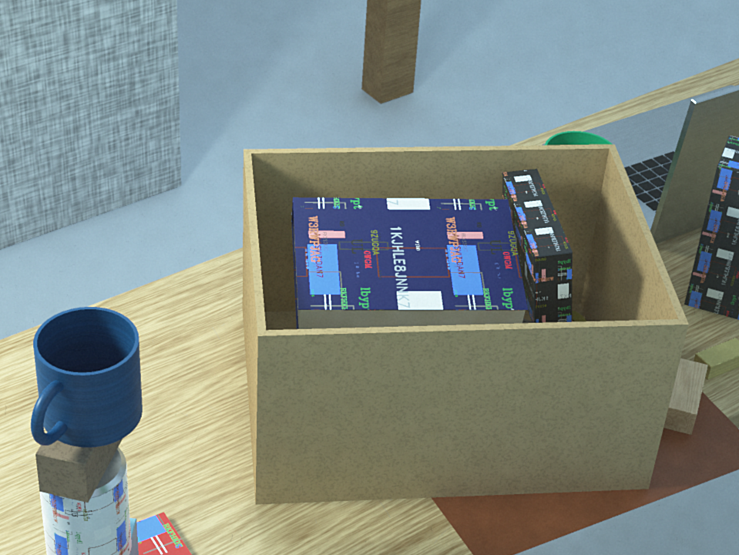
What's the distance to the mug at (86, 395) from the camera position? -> 1.21 meters
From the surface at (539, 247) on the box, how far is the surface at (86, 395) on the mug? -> 0.5 meters
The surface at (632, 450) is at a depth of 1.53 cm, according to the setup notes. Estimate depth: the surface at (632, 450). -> Roughly 1.53 meters. The 1.53 cm figure must have the wrong number or unit.
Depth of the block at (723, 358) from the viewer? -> 1.7 meters
